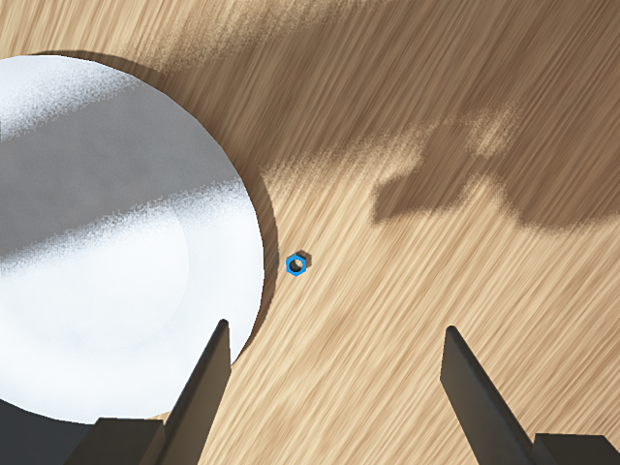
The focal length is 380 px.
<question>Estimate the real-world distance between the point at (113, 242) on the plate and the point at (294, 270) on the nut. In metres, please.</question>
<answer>Just about 0.119 m.</answer>
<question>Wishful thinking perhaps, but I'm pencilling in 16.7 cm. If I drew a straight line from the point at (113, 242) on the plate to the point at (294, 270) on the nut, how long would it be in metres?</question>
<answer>Close to 0.119 m.</answer>
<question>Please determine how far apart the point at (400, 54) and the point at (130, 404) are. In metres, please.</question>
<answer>Around 0.29 m.</answer>
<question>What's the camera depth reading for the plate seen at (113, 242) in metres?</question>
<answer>0.249 m from the camera.</answer>
